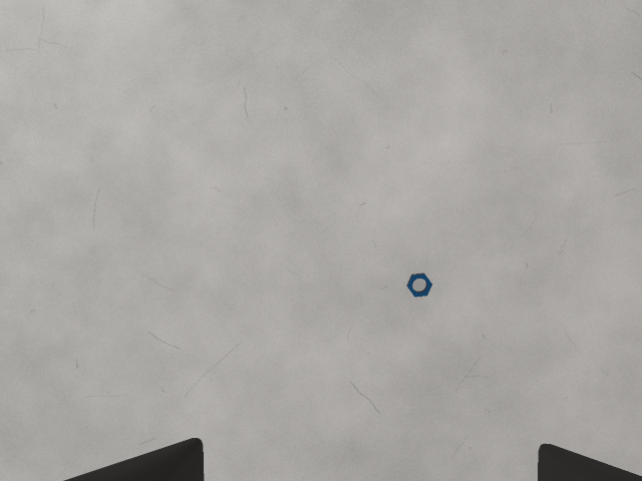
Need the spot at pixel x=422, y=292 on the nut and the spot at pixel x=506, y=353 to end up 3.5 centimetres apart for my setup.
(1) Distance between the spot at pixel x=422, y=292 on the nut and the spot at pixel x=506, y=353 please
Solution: Roughly 4.8 centimetres in a straight line.
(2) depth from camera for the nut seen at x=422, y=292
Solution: The camera is 23.8 centimetres from the nut seen at x=422, y=292.
